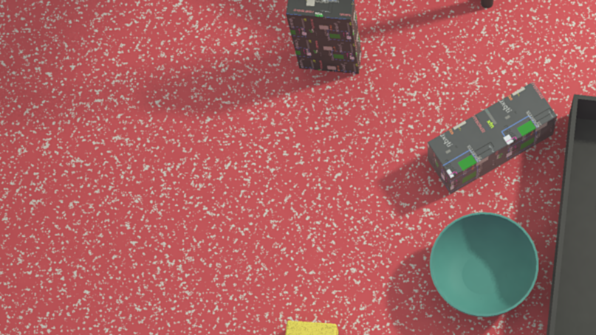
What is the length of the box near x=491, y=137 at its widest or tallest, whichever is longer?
It measures roughly 0.2m.
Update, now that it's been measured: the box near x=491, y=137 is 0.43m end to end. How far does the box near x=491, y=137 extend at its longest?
From what you told me, 0.43m.
